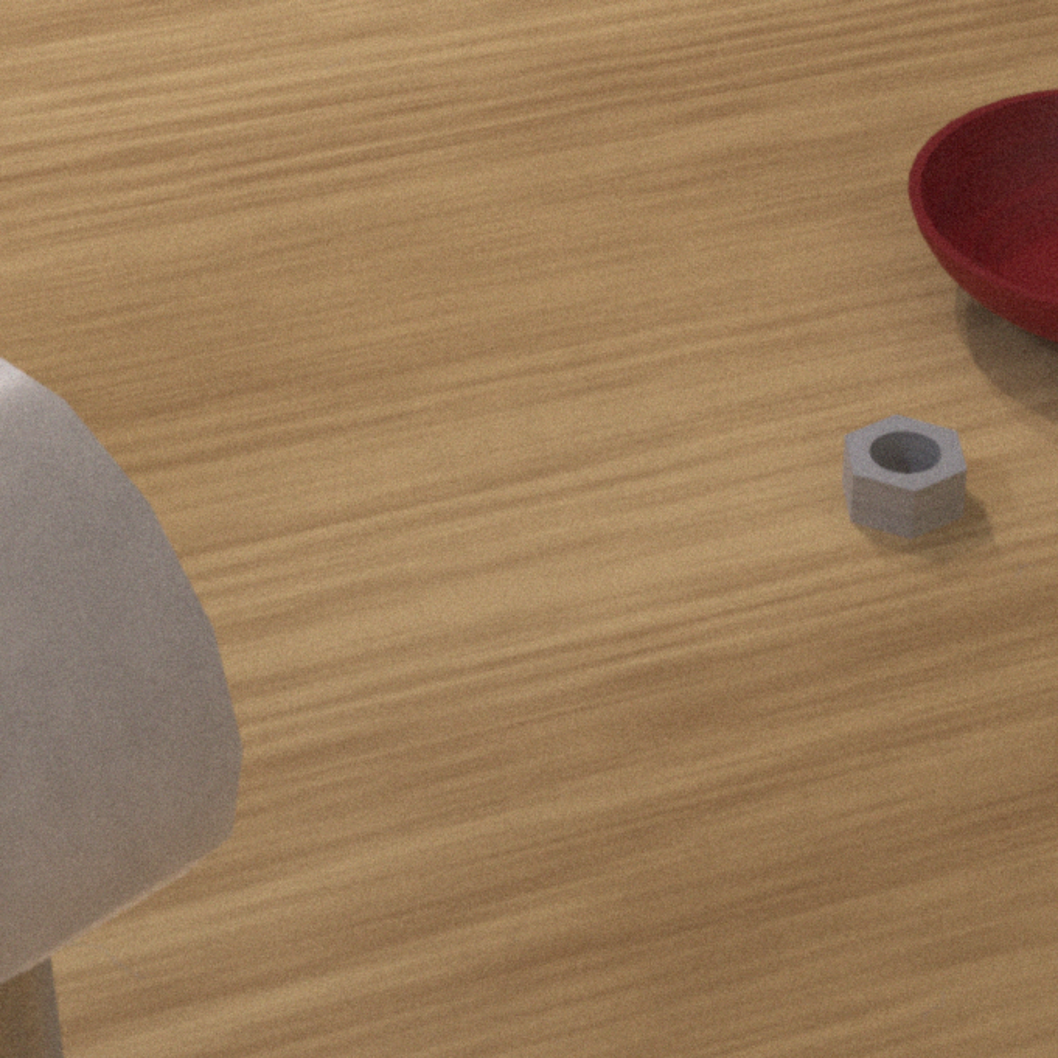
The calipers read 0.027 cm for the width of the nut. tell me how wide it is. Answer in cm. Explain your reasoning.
0.027 cm can't be right, so I'll go by the picture.
Distance from the camera ≈ 78.0 cm
Opposite edges: (842, 476), (965, 476)
Size in pixels = 965 - 842 = 123 px
Focal length ≈ 3500 px
Actual size = distance from the camera · size in pixels / focal length = 78.0 · 123 / 3500 = 2.7 cm
